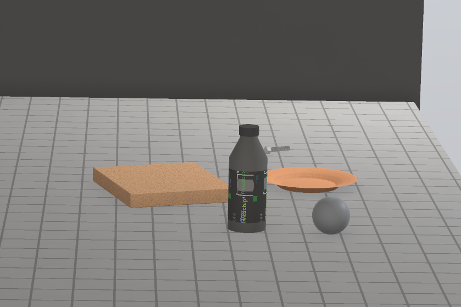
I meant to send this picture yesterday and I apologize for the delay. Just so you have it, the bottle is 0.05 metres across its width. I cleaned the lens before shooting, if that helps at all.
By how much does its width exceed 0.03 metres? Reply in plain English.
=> Going by the figure you gave, it's 0.02 metres.
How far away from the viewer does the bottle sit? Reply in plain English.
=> 3.15 metres from the camera.
